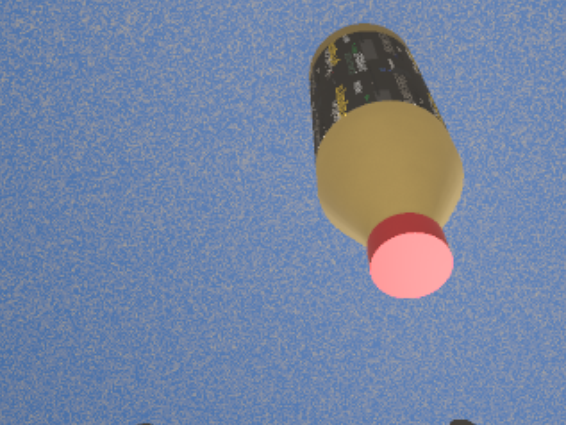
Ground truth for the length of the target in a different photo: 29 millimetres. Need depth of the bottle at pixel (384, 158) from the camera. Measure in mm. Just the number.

266

